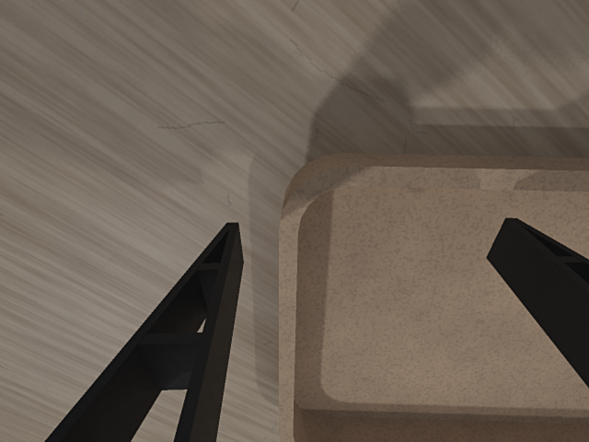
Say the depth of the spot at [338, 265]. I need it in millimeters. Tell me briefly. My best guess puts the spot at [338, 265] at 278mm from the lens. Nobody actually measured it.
The camera sees the spot at [338, 265] at a depth of 152mm.

